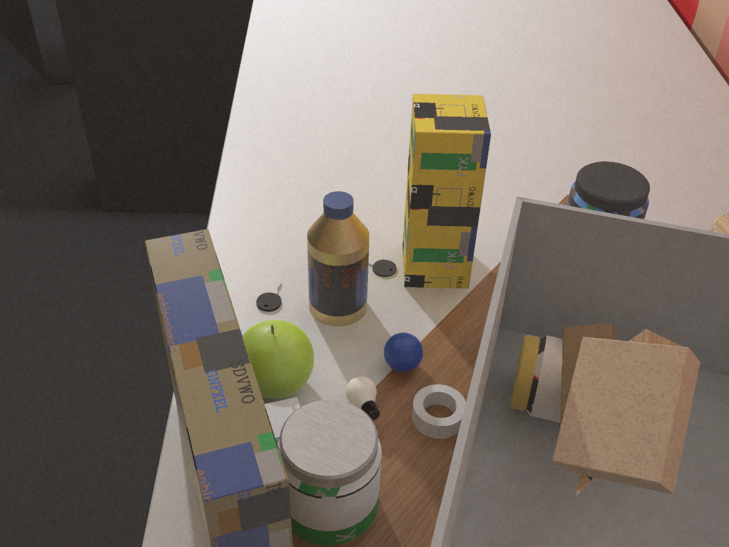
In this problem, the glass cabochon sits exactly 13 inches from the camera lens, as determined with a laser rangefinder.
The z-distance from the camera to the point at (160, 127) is 78 inches.
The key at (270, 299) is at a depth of 36 inches.
